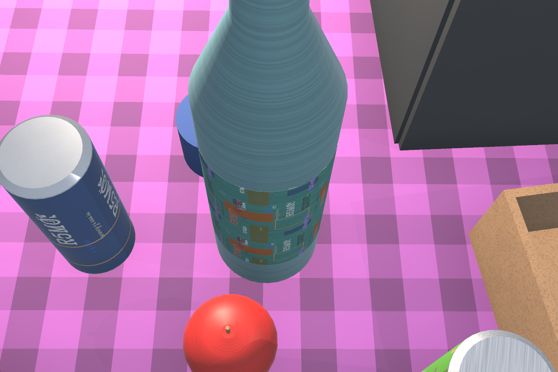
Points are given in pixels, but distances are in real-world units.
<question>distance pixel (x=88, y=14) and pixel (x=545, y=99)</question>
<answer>about 39.4 centimetres</answer>
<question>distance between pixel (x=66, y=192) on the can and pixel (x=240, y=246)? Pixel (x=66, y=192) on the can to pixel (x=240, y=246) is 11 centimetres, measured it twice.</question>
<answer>11 centimetres</answer>
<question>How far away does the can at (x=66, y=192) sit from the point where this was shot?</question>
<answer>about 31.8 centimetres</answer>
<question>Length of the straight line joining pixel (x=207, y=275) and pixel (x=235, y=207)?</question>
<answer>about 12.3 centimetres</answer>
